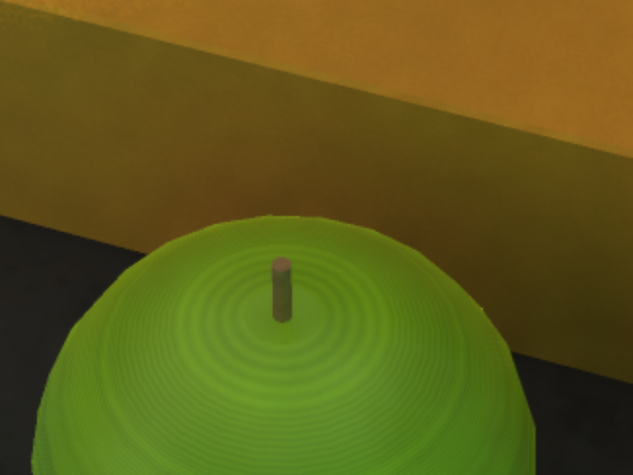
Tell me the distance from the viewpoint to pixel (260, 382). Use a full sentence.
Pixel (260, 382) has a depth from the camera of 0.404 metres.

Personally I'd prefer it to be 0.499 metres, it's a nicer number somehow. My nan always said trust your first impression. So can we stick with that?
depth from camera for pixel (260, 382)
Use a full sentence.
Pixel (260, 382) is at a depth of 0.404 metres.

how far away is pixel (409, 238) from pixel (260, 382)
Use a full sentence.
The Euclidean distance from pixel (260, 382) to pixel (409, 238) measures 0.077 metres.

